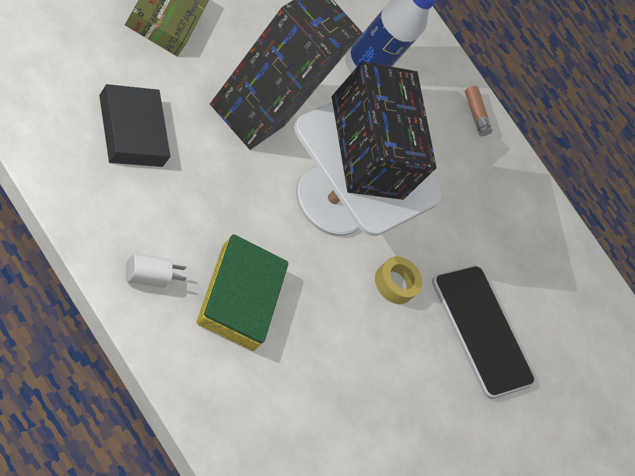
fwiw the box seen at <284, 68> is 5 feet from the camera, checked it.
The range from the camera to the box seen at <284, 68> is 5 feet.
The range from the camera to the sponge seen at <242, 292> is 5 feet.
